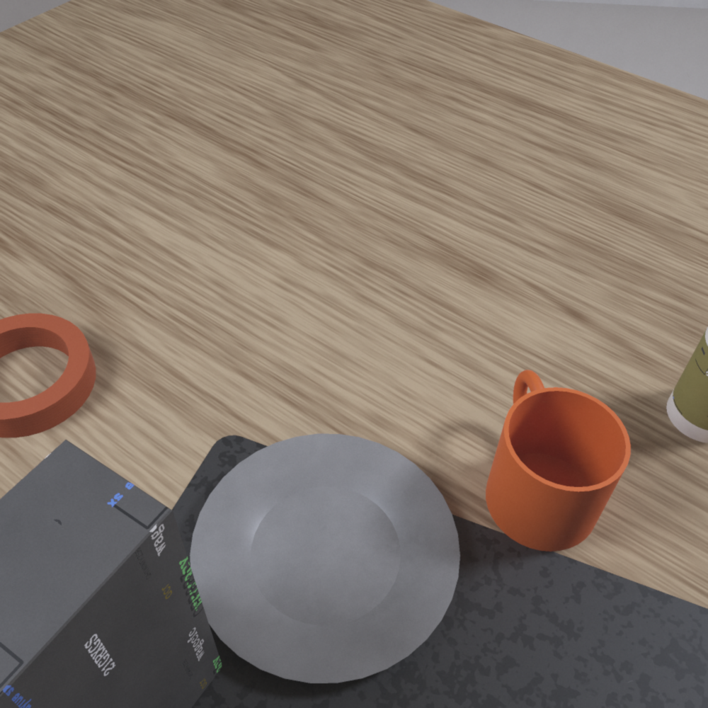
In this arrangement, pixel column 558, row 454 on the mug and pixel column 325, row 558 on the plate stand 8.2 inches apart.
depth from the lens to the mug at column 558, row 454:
24.9 inches
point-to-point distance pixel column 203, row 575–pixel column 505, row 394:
11.8 inches
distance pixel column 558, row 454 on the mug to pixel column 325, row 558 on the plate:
8.2 inches
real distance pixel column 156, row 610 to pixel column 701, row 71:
117.8 inches
